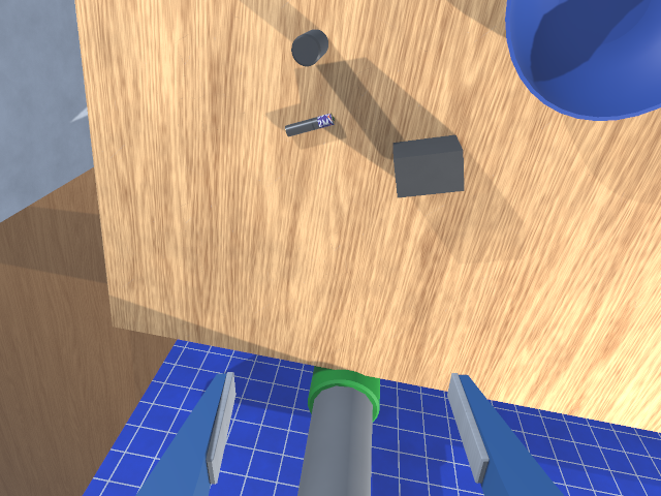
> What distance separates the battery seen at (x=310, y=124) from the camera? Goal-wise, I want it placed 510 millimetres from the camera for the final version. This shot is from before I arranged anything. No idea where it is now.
about 407 millimetres
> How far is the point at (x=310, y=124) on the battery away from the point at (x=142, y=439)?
about 546 millimetres
